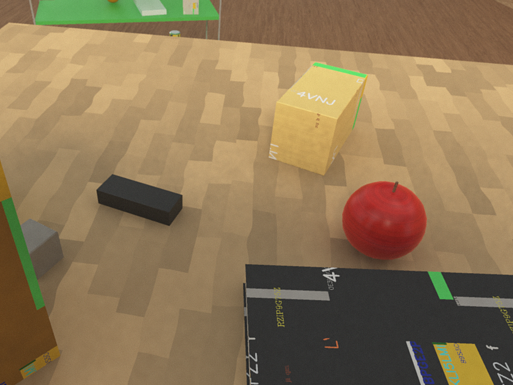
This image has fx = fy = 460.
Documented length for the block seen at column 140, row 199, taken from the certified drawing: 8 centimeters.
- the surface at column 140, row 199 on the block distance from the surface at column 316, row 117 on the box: 19 centimeters
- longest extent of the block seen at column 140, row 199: 8 centimeters
